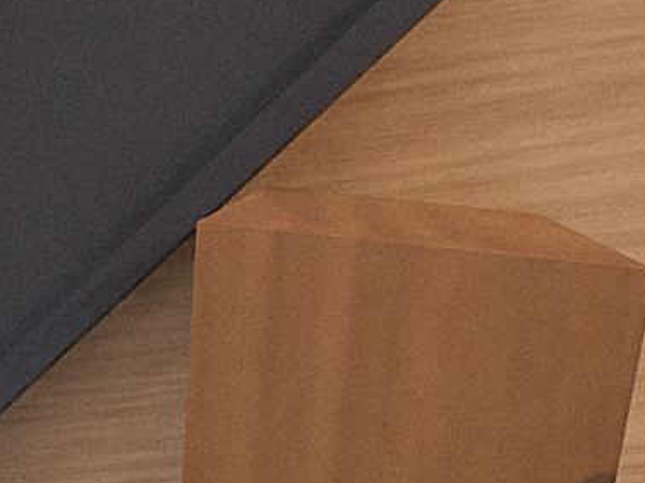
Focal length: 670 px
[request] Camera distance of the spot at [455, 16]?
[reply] 131 mm.
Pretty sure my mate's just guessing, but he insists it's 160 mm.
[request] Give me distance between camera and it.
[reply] 131 mm.
